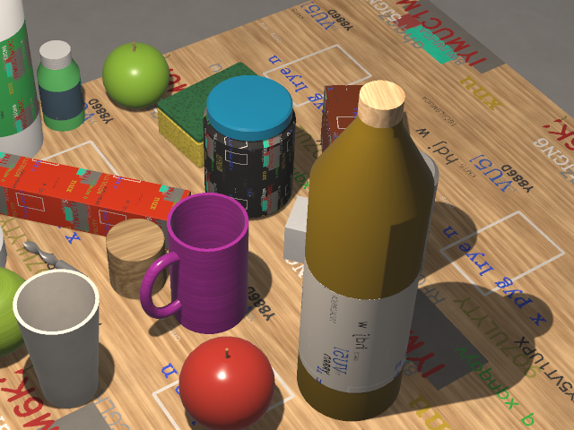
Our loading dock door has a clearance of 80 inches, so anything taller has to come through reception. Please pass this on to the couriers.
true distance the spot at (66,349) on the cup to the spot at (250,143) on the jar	10 inches
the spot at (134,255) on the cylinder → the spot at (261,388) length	7 inches
